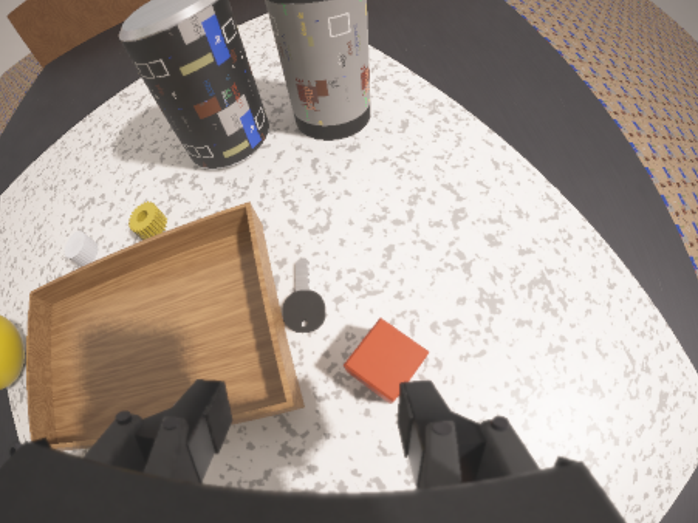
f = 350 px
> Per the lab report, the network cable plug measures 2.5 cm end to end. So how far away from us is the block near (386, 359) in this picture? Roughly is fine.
15 cm, roughly.
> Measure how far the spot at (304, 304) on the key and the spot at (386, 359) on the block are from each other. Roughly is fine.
roughly 6 cm
